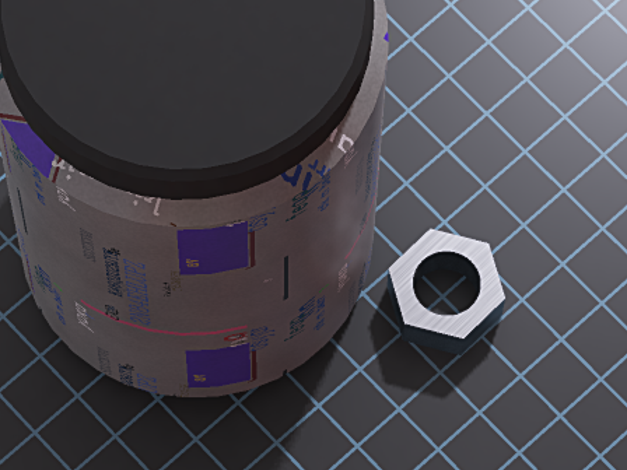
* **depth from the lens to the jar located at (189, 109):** 0.754 m
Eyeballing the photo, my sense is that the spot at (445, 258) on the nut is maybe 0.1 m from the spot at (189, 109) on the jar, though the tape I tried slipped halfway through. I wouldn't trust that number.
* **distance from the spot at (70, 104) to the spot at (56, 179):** 0.022 m
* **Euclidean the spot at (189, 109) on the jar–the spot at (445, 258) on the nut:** 0.153 m
